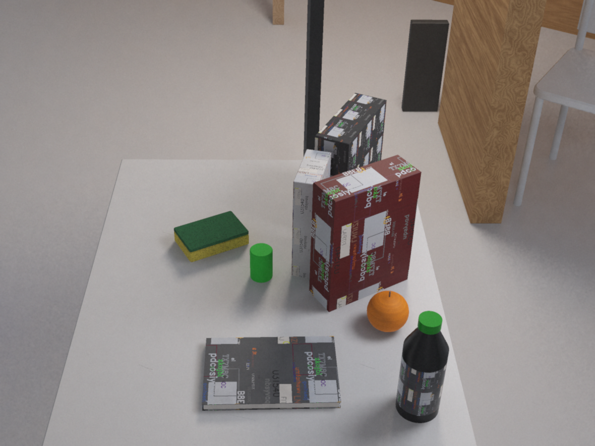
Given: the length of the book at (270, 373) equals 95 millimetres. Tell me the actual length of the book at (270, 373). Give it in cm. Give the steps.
Physical size = 9.5 cm (your figure)
No estimate is needed, so the answer is 9.5 cm.
